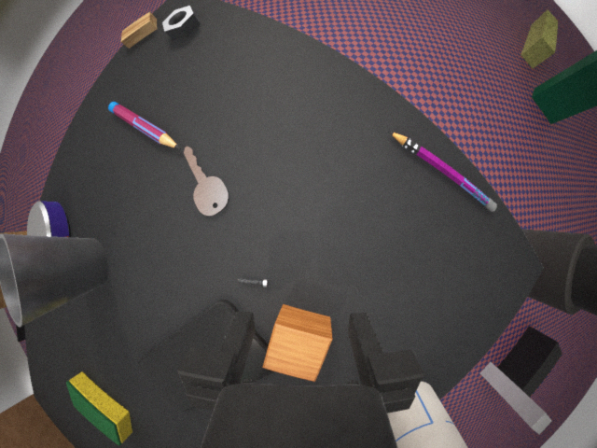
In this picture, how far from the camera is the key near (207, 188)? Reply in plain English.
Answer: The distance between the lens and the key near (207, 188) is 0.157 m.
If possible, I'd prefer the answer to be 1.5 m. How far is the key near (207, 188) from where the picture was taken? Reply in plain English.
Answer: The depth at the key near (207, 188) is 0.157 m.
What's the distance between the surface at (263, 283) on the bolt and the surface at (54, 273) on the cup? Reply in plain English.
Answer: Measured point to point, the surface at (263, 283) on the bolt and the surface at (54, 273) on the cup are 0.166 m apart.
